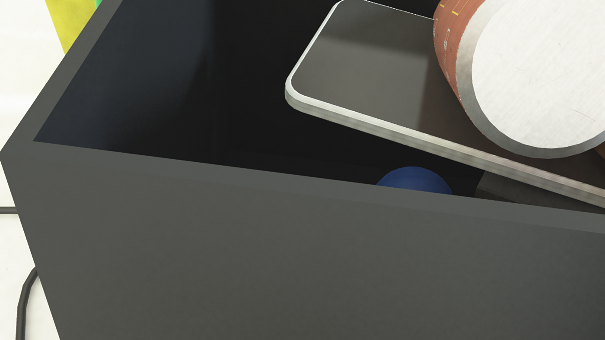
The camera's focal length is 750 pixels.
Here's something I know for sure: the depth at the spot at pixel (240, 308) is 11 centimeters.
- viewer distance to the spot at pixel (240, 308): 11 centimeters
